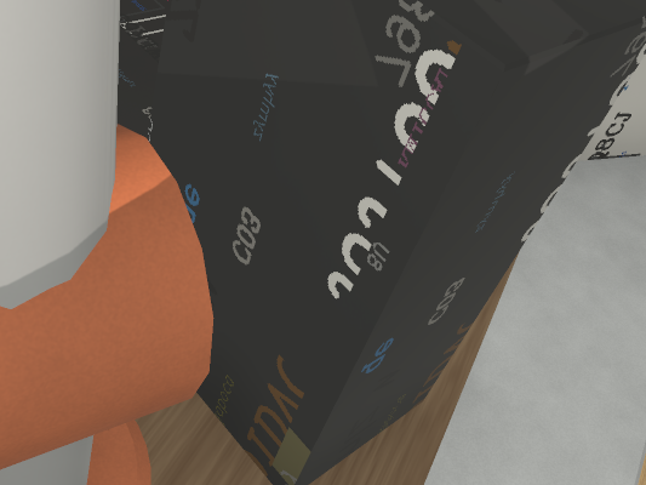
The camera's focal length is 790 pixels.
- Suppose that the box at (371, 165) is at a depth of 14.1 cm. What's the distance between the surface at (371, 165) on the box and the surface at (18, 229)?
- around 6.5 cm
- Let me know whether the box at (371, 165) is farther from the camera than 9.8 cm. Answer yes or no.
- yes
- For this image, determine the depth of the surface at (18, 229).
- around 9.6 cm
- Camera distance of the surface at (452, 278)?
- around 17 cm
